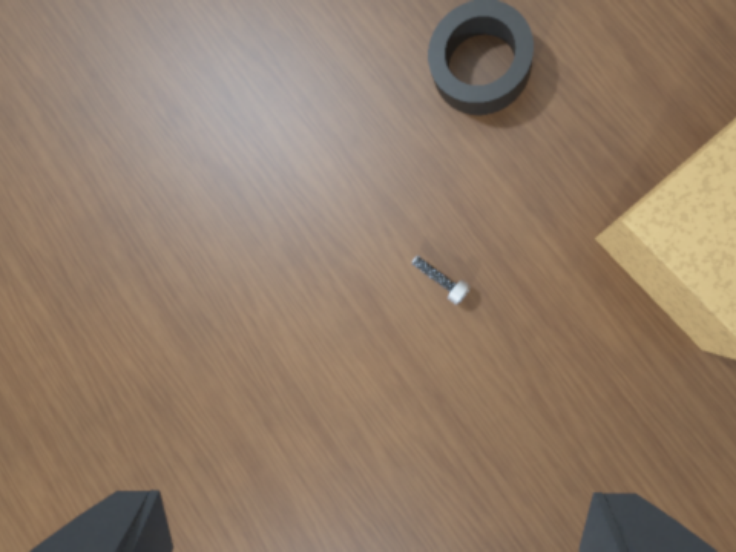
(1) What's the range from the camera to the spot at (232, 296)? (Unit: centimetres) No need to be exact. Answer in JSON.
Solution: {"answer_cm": 30}
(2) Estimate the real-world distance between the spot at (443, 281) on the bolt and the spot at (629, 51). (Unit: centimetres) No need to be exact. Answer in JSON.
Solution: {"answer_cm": 14}
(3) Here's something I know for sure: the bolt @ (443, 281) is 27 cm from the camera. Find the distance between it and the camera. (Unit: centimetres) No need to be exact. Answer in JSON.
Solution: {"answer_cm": 27}
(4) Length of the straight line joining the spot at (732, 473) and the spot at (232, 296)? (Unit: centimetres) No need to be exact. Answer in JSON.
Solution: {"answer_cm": 25}
